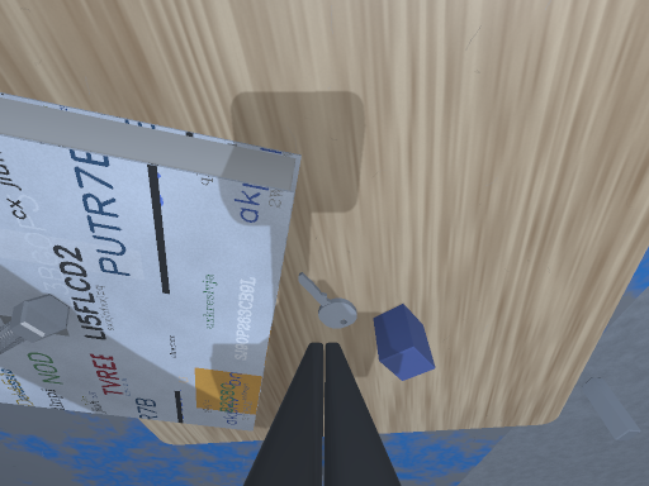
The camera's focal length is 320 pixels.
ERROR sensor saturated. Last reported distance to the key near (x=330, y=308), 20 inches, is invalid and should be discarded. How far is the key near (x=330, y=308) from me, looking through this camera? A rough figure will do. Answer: 7 inches
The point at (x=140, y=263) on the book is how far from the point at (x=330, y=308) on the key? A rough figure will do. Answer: 4 inches
